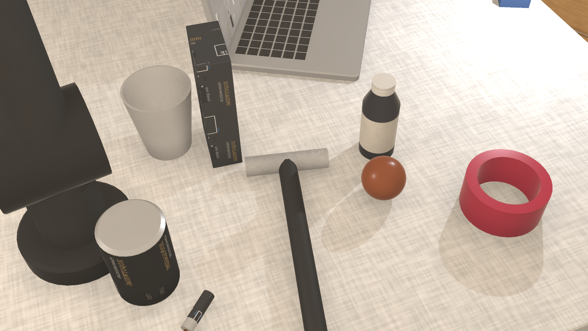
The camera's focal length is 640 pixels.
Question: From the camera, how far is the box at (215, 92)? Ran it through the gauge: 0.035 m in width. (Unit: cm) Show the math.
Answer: Actual size = 3.5 cm (your figure)
Edge pixels: (198, 97), (234, 91)
Size in pixels = √((234 - 198)² + (97 - 91)²) = 36 px
Distance from the camera = focal length × actual size / size in pixels = 640 × 3.5 / 36 = 62.2 cm
